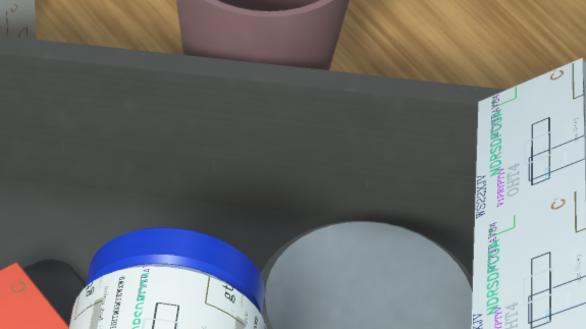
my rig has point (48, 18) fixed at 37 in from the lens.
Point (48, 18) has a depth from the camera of 37 in.
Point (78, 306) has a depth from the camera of 27.2 in.
